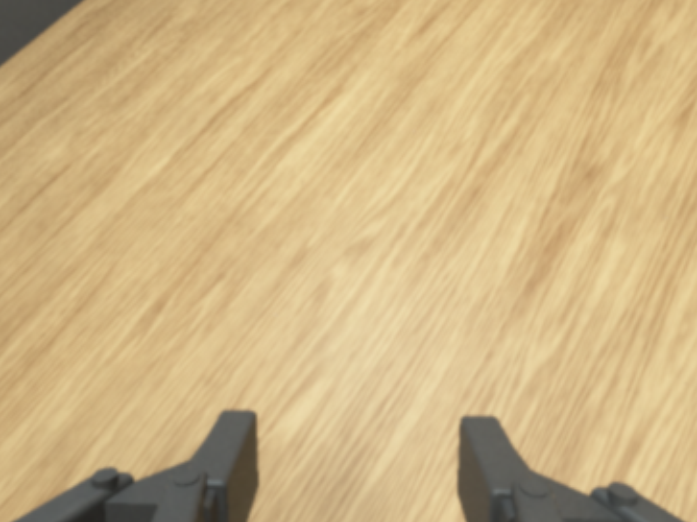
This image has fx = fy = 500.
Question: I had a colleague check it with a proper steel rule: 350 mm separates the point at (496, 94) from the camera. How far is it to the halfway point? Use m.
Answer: That comes to 0.175 meters.

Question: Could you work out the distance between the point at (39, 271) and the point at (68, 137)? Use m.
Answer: Straight line: 0.13 meters.

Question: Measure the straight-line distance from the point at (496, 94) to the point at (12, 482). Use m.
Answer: Straight line: 0.375 meters.

